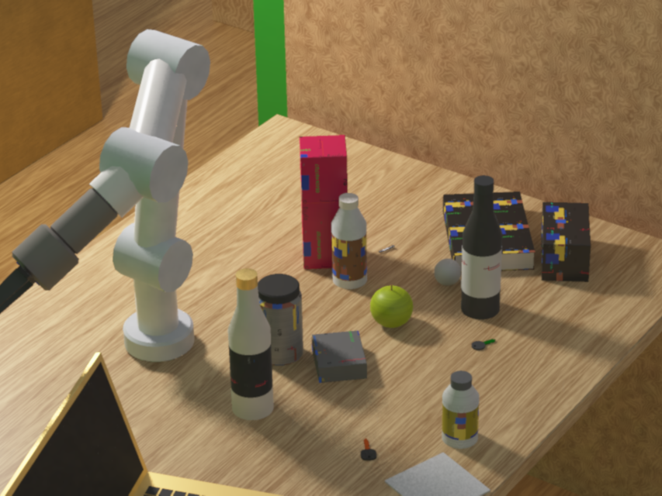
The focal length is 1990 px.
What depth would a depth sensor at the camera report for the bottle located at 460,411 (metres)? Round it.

around 2.8 m

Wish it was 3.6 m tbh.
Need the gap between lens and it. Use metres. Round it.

around 2.8 m

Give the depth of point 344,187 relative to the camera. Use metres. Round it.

around 3.1 m

